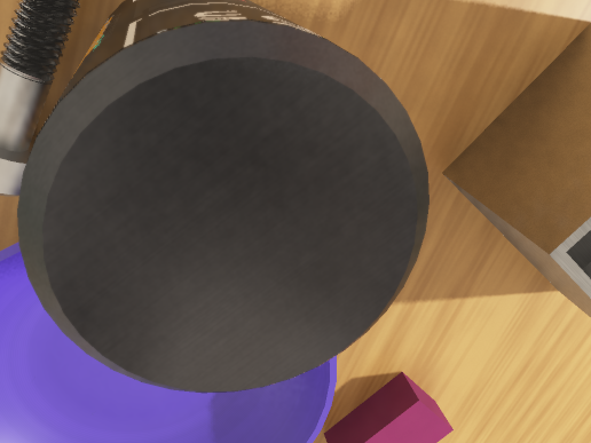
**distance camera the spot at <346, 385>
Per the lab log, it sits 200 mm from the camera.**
200 mm

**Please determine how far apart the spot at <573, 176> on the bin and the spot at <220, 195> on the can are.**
about 105 mm

